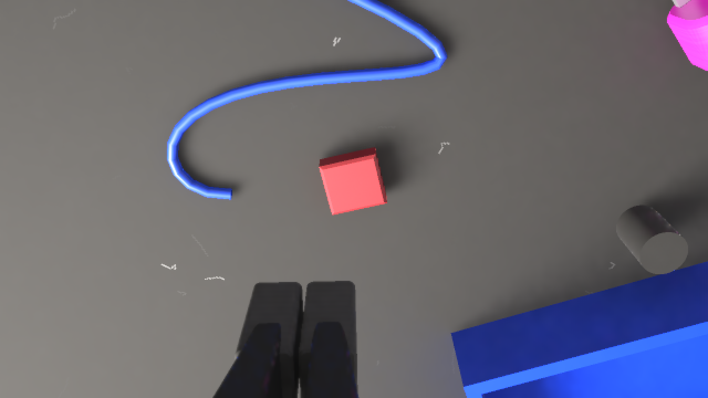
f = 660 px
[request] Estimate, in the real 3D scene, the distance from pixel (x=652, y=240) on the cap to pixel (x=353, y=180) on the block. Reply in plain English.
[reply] 13.9 cm
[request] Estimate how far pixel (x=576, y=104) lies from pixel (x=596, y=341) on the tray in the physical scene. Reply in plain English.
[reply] Around 11.3 cm.
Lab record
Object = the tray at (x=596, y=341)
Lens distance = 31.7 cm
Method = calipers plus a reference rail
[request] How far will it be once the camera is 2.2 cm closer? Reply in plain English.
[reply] That would be 29.5 cm.
